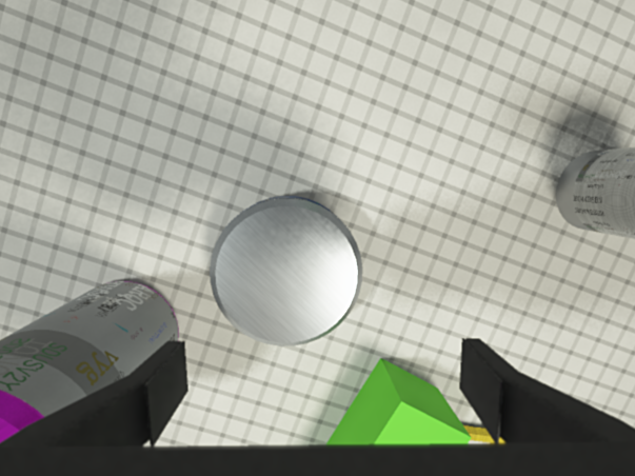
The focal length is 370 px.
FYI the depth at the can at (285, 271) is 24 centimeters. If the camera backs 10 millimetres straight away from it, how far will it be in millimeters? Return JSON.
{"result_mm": 250}
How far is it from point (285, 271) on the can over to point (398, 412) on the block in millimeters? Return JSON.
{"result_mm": 119}
